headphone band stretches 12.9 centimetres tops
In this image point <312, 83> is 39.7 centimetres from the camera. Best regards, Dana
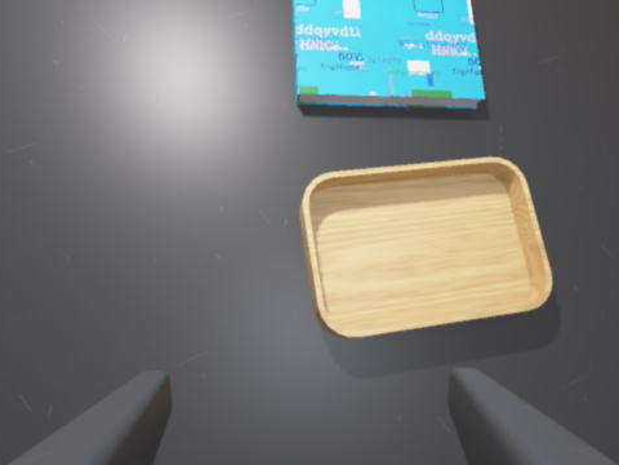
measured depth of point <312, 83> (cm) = 39.7
